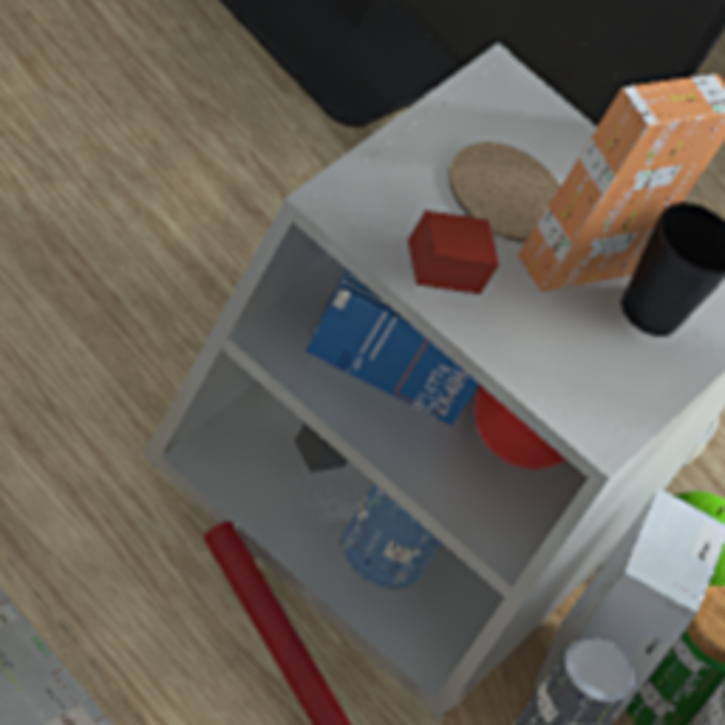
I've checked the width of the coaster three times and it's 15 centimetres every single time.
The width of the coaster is 15 centimetres.
